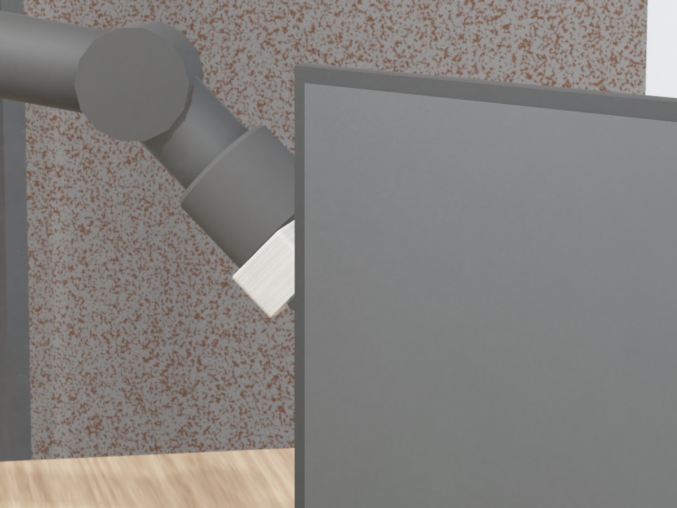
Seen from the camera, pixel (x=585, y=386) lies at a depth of 986mm.
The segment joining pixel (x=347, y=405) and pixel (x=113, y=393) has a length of 3210mm.
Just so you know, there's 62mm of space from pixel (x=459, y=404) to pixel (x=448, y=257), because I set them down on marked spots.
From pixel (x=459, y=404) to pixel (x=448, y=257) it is 62mm.
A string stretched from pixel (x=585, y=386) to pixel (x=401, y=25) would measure 2685mm.
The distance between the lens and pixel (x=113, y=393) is 3914mm.
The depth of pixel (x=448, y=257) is 956mm.
